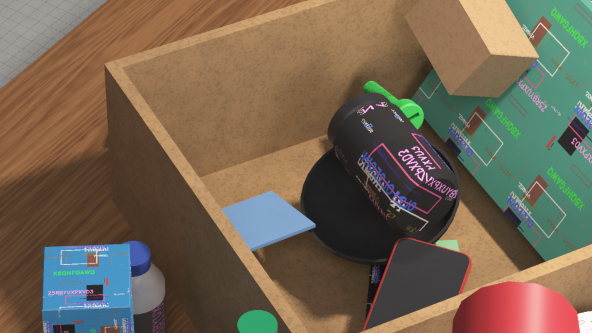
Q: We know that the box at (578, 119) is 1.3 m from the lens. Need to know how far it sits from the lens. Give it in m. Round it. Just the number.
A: 1.3
